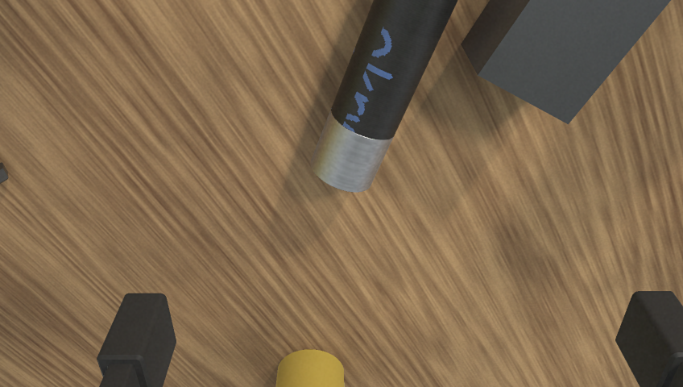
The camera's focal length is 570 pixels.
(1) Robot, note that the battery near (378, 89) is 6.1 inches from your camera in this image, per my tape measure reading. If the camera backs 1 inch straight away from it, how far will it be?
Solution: 7.1 inches.
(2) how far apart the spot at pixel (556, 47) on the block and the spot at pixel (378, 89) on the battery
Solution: 1.8 inches.
